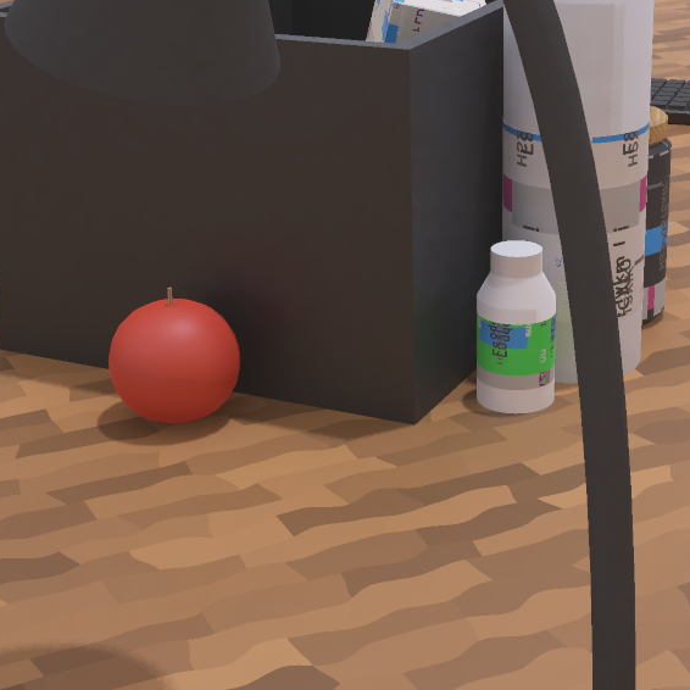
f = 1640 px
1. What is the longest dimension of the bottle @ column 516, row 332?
101 mm
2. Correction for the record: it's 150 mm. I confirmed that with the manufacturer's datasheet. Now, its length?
150 mm
